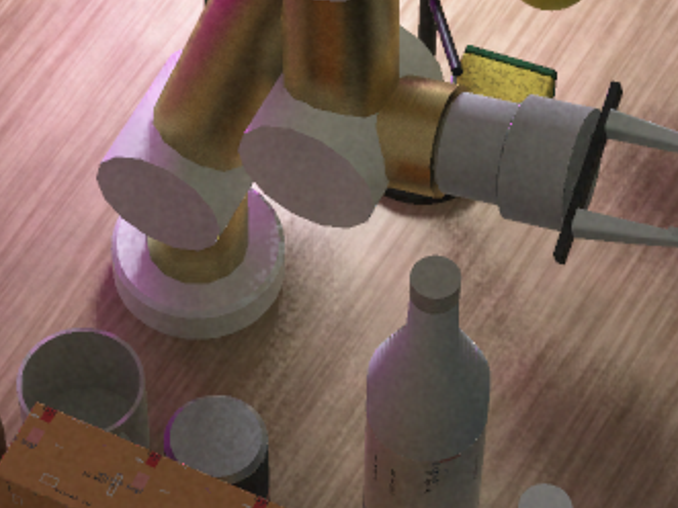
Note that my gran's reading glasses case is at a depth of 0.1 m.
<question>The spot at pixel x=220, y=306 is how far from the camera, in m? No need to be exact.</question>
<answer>It's roughly 2.1 m from the lens.</answer>
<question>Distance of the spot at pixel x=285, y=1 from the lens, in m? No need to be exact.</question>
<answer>It's roughly 1.8 m from the lens.</answer>
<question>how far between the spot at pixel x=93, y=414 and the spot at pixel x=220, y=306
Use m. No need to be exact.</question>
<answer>That's roughly 0.1 m.</answer>
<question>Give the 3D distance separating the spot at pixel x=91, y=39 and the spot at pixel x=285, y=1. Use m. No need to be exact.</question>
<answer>They're about 0.5 m apart.</answer>
